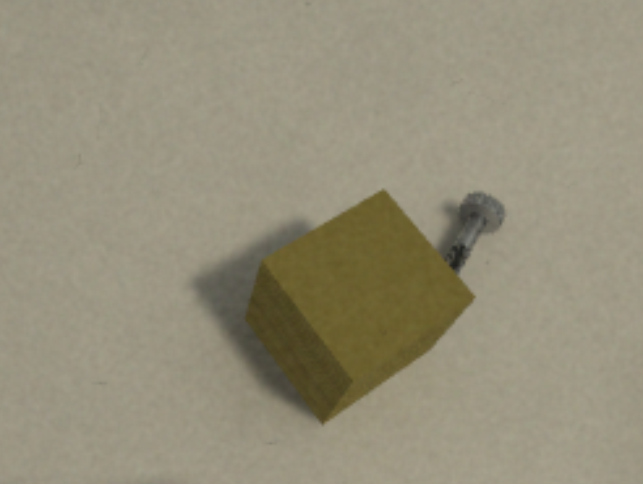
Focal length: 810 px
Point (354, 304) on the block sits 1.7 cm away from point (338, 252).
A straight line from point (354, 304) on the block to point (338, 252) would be 1.7 cm long.
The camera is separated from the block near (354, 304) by 23.2 cm.
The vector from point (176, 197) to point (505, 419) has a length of 13.6 cm.
